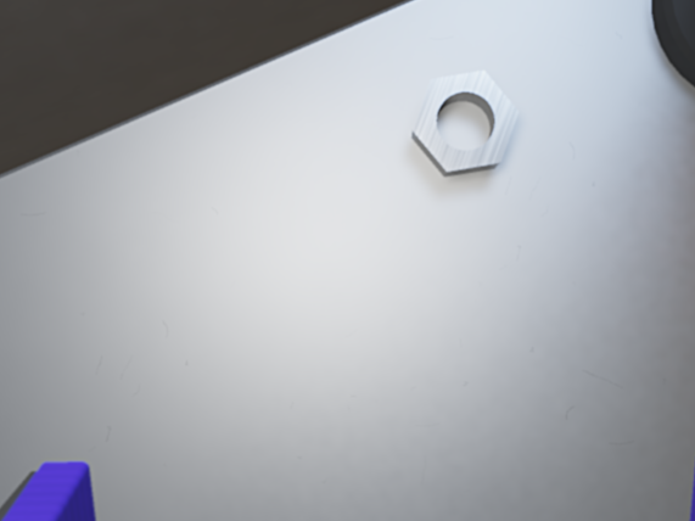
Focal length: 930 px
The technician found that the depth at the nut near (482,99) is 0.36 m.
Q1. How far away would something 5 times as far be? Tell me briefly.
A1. It works out to 1.8 m.

